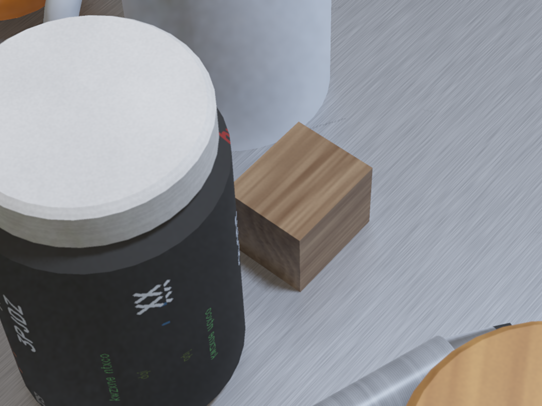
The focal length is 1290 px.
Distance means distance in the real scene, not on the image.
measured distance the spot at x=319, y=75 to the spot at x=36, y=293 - 0.16 m
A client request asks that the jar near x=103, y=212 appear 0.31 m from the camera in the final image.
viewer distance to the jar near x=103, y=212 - 0.29 m
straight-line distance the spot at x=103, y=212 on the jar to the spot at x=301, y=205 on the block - 0.11 m
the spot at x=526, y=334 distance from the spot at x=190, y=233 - 0.09 m
